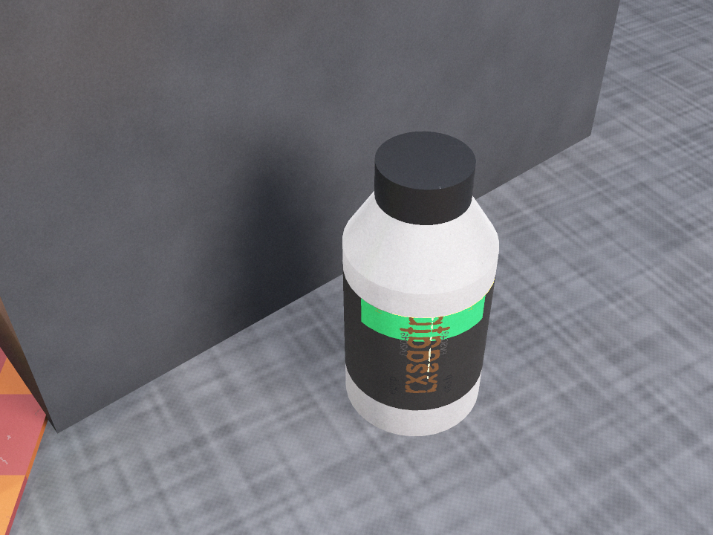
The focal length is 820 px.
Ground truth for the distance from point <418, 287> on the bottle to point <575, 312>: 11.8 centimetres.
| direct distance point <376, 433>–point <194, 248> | 9.2 centimetres. |
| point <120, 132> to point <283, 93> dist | 6 centimetres. |
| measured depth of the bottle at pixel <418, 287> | 24.6 centimetres. |
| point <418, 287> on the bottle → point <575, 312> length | 11.8 centimetres. |
